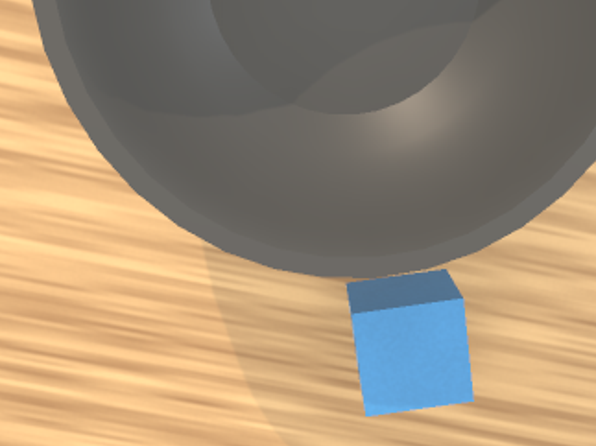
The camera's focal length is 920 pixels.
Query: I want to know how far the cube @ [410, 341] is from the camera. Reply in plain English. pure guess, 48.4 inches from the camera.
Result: It's 5.8 inches away.
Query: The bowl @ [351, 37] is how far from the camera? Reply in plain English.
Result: It's 6 inches away.
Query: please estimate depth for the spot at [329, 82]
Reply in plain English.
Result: It's roughly 6 inches from the lens.
